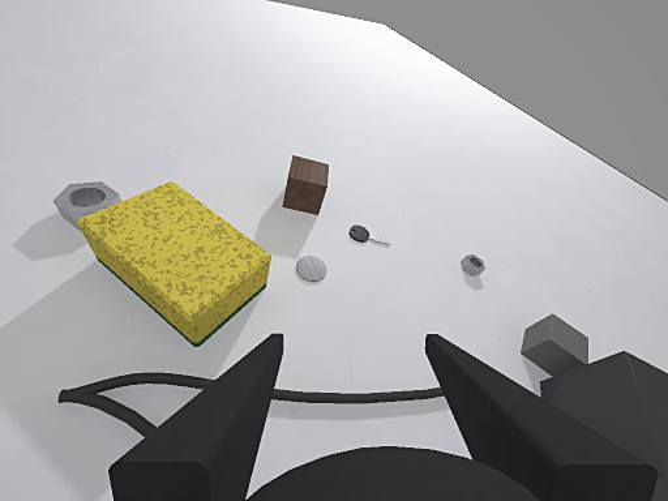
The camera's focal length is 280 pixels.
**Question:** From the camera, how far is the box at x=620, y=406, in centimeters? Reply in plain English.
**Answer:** Maybe 16.3 cm.

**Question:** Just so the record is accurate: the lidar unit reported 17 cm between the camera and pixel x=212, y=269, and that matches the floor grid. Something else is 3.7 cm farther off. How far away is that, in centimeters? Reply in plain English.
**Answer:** It works out to 20.7 cm.

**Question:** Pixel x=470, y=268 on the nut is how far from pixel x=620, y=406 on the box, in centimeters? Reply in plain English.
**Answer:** 14.3 cm

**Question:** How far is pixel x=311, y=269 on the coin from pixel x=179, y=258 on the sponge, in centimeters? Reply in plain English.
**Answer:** 10.1 cm

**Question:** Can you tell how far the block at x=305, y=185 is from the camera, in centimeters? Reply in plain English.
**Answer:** That's 25.9 cm.

